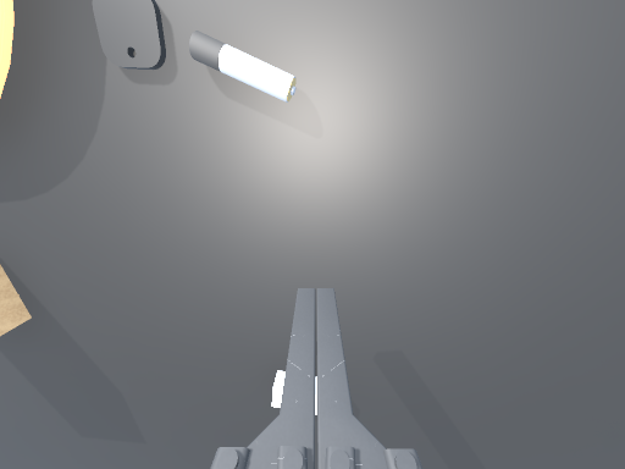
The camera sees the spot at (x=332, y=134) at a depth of 115 millimeters.
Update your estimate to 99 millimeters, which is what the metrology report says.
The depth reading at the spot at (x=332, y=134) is 99 millimeters.
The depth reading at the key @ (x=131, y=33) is 90 millimeters.
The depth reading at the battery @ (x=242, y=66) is 85 millimeters.
